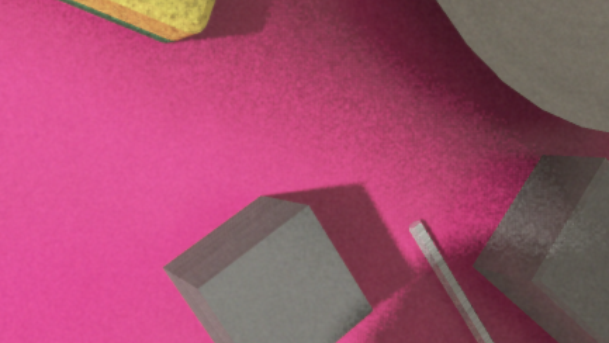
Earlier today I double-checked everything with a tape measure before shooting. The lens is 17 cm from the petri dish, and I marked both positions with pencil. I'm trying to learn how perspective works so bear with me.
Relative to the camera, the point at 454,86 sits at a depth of 23 cm.
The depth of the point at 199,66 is 20 cm.
